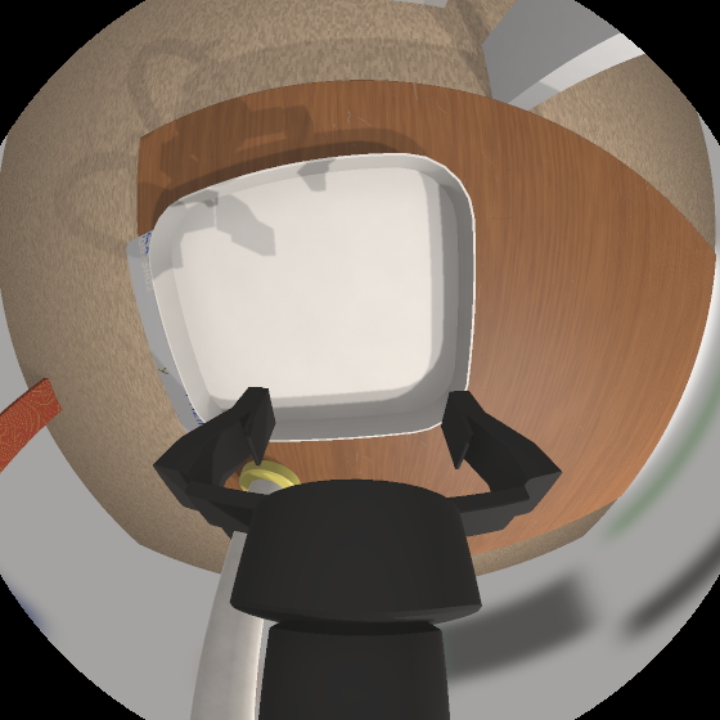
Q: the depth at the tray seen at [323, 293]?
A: 22.8 cm
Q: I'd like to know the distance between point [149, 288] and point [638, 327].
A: 68.1 cm
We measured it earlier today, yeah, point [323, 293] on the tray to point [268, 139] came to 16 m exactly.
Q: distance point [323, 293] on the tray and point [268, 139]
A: 16 m can't be right. It looks like about 16.1 cm.
